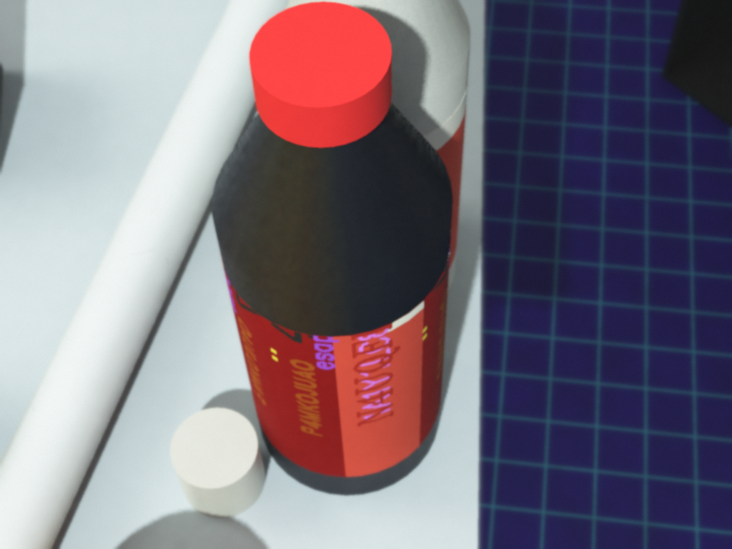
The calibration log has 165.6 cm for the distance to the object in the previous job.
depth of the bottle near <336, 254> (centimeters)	27.5
